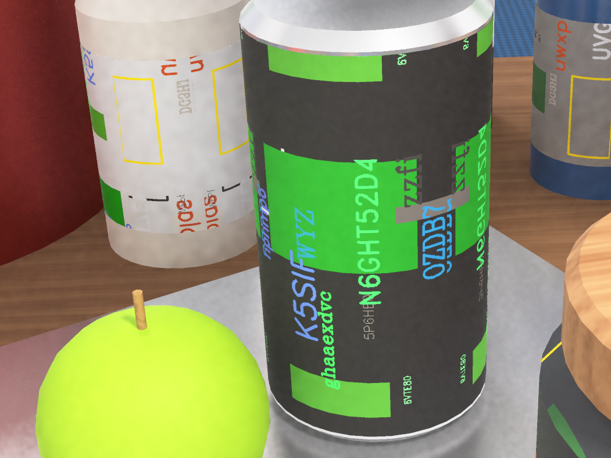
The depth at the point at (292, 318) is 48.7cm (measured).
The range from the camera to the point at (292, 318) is 48.7cm.
